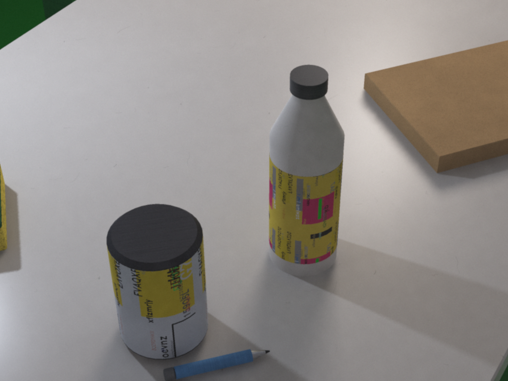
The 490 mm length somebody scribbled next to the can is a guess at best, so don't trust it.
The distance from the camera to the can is 687 mm.
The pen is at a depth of 734 mm.
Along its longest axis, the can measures 126 mm.
